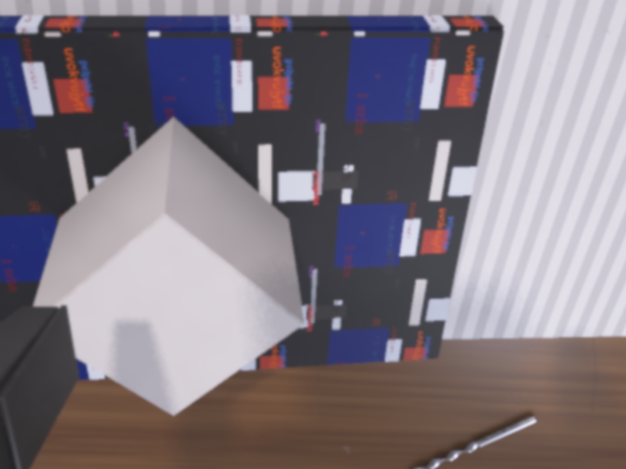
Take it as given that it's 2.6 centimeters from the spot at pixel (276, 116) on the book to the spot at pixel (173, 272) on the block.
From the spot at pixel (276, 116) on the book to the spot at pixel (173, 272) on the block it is 2.6 centimeters.
